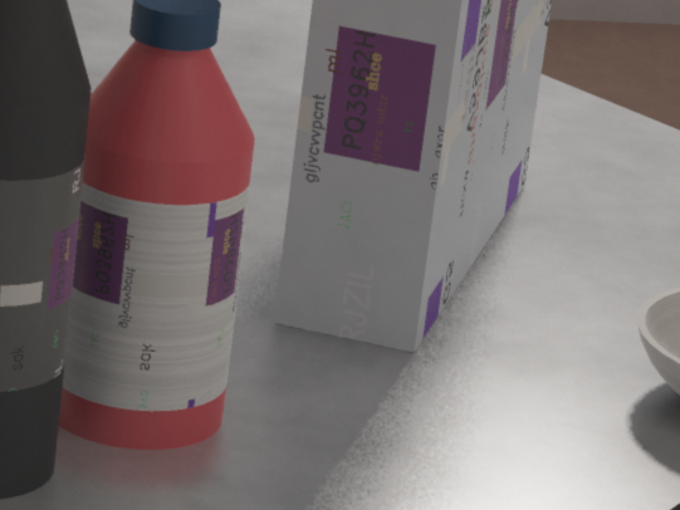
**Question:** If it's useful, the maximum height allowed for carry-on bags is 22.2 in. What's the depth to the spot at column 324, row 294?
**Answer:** 53.9 in

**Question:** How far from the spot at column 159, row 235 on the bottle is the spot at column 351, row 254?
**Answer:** 5.7 in

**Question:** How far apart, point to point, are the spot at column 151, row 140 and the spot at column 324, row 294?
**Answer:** 6.5 in

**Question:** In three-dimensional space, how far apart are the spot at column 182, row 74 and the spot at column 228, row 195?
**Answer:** 1.8 in

